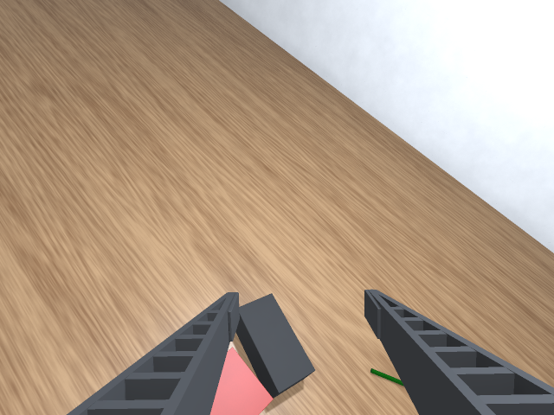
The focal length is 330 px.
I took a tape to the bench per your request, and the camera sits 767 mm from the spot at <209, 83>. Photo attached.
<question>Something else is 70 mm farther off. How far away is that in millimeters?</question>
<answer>837 mm</answer>
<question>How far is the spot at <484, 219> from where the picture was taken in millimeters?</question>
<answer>roughly 752 mm</answer>
